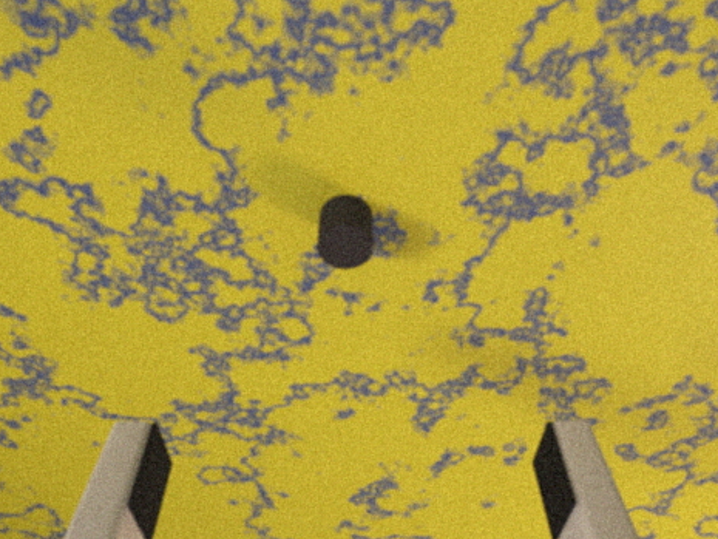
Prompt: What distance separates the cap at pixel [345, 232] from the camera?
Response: about 15.3cm

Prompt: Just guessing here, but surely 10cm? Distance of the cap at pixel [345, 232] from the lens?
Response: about 15.3cm

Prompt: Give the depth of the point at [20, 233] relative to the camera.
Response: about 17.2cm

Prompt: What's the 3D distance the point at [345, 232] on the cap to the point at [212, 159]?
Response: about 4.1cm

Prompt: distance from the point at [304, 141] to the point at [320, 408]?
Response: about 11.8cm

